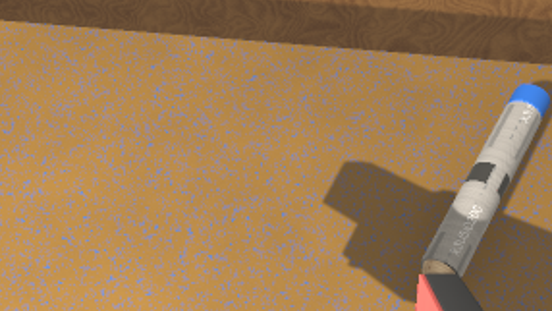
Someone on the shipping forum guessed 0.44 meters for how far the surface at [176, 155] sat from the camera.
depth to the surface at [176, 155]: 0.33 meters.
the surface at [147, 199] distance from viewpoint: 0.317 meters.
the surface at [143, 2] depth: 0.832 meters.
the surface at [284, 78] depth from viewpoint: 0.355 meters.
